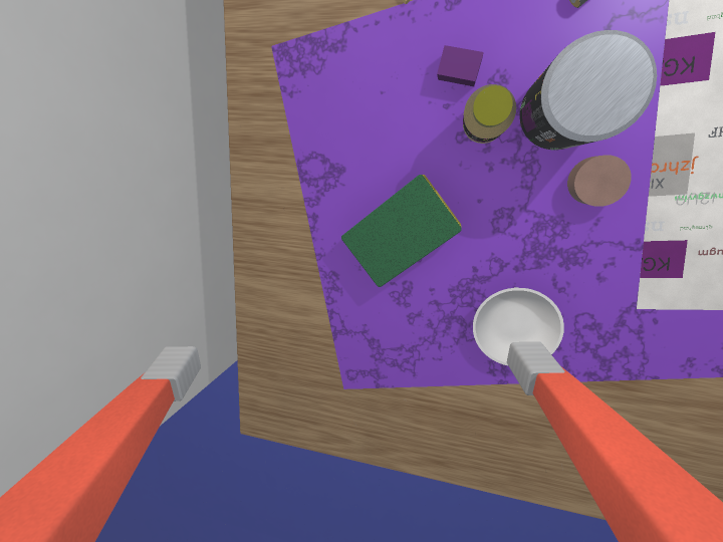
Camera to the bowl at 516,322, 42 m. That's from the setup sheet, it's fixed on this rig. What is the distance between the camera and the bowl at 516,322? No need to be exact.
I think there's been a mix-up: it looks like 42 cm, not 42 m.
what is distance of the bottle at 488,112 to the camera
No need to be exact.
30 cm from the camera.
